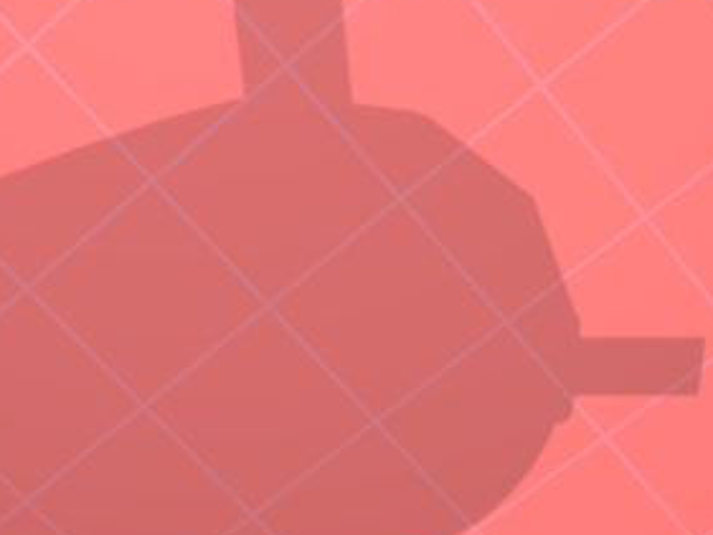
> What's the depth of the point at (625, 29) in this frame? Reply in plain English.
The point at (625, 29) sits about 15.7 cm away.
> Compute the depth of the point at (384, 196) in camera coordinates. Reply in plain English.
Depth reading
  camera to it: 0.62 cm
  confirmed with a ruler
Roughly 16.3 cm. The 0.62 cm figure must have the wrong number or unit.
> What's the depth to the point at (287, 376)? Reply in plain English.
Looks like 17.2 cm.
